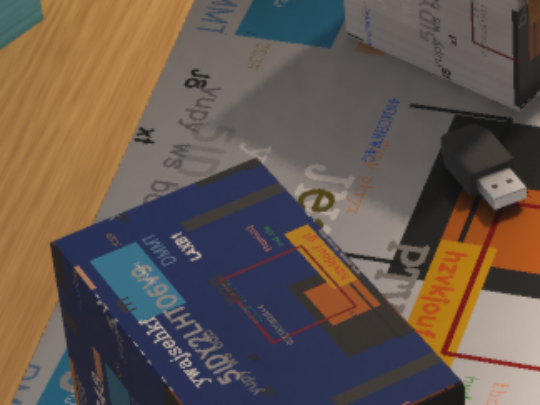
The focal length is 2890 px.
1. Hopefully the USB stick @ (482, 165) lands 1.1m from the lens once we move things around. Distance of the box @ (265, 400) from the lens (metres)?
Roughly 0.774m
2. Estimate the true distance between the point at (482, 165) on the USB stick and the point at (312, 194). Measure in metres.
Roughly 0.057m
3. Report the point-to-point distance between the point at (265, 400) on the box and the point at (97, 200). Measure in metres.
Roughly 0.19m
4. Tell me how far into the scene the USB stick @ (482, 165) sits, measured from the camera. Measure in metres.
Roughly 0.932m
